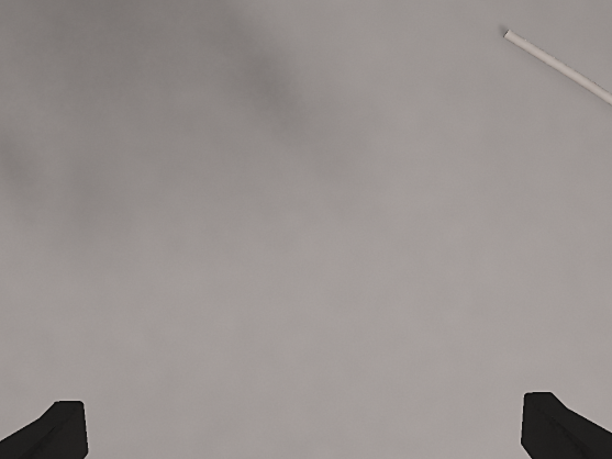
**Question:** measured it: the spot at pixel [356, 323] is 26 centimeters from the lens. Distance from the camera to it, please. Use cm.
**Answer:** The camera is separated from the spot at pixel [356, 323] by 26 cm.

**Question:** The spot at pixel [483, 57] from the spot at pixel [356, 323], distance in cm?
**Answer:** Measured in 3D, the distance from the spot at pixel [483, 57] to the spot at pixel [356, 323] is 23.3 cm.

